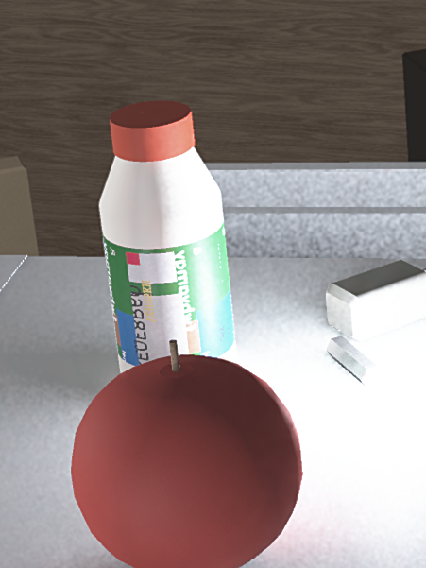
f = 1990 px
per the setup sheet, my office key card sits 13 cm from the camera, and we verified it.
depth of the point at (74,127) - 425 cm
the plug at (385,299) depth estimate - 79 cm
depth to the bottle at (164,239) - 73 cm
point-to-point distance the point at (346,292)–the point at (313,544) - 16 cm
